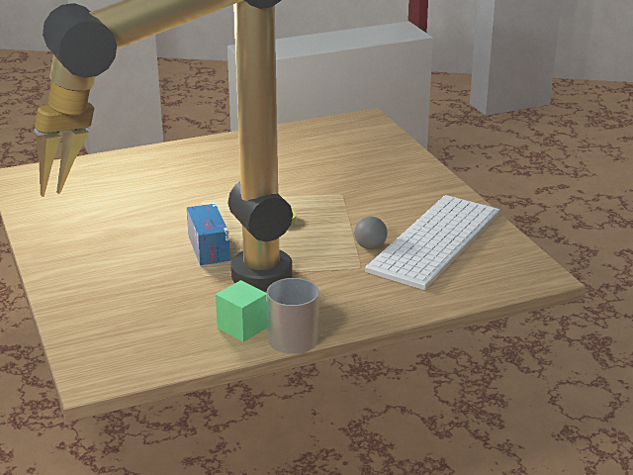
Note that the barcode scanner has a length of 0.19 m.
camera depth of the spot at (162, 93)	4.6 m
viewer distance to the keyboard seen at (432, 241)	2.22 m
